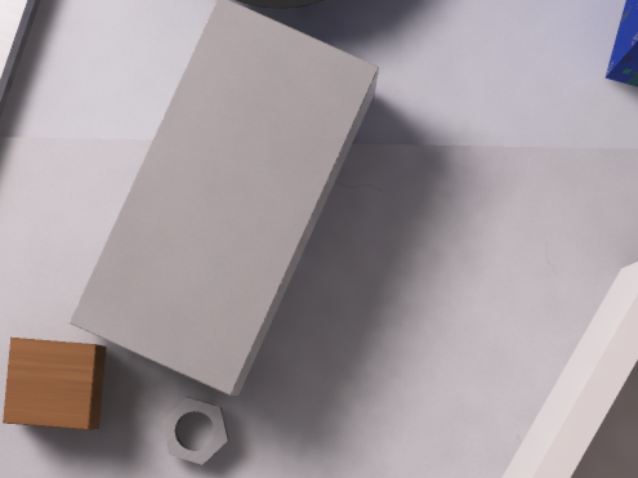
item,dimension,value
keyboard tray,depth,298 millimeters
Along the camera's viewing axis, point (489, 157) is 623 millimeters out.
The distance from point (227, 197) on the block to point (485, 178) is 96 millimeters.
